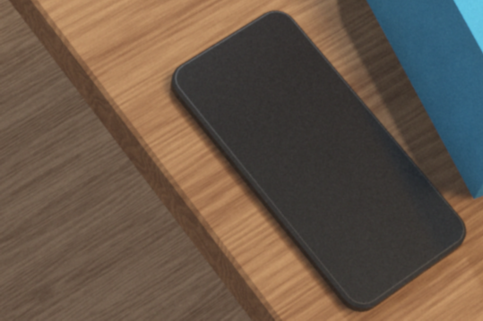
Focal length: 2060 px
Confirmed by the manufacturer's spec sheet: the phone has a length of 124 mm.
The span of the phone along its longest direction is 124 mm.
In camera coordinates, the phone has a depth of 806 mm.
